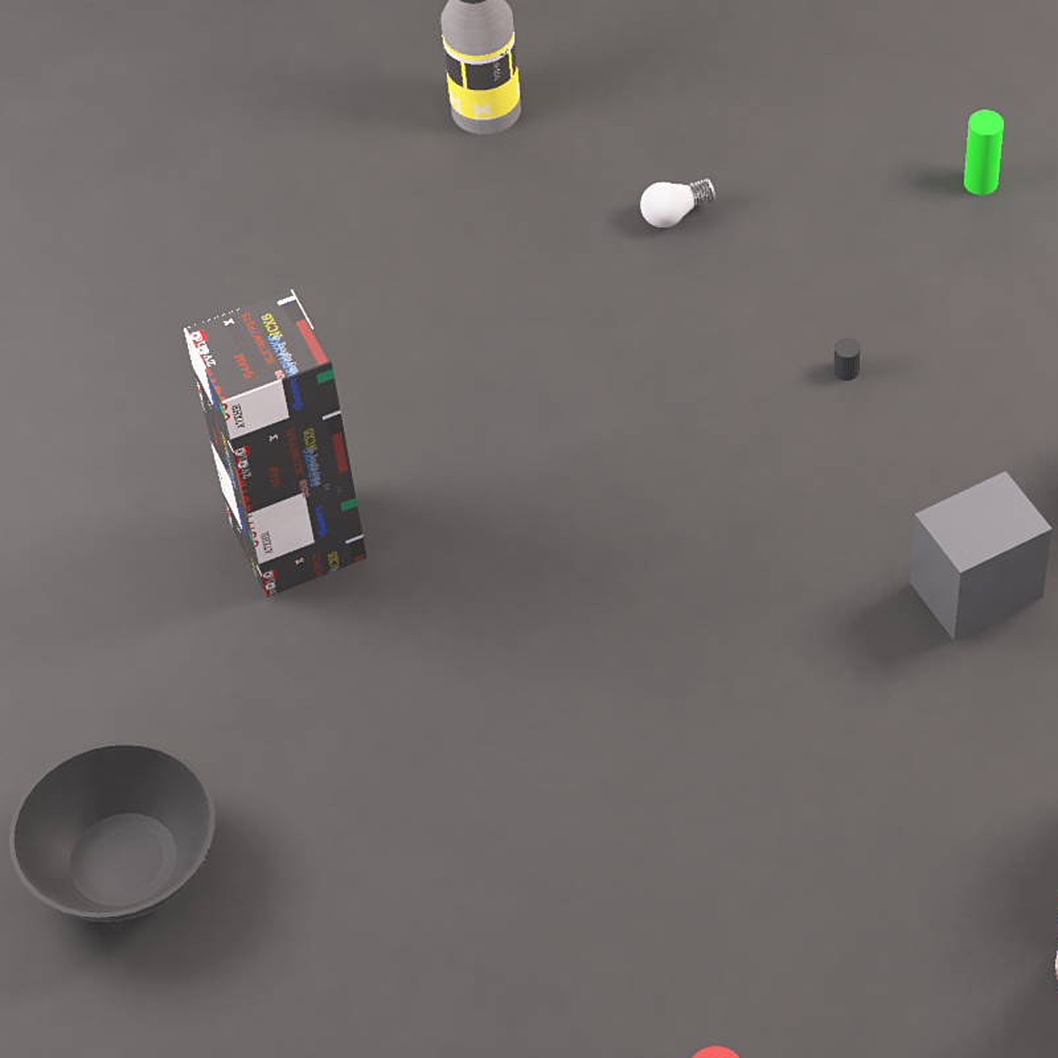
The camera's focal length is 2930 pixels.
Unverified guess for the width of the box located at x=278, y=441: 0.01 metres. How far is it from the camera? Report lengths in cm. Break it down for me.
Actual size ≈ 8.2 cm
Endpoints: (216, 458), (343, 428)
Size in the image = √((343 − 216)² + (458 − 428)²) = 130 px
Distance = focal length × actual size ÷ size in the image = 2930 × 8.2 ÷ 130 = 184.8 cm
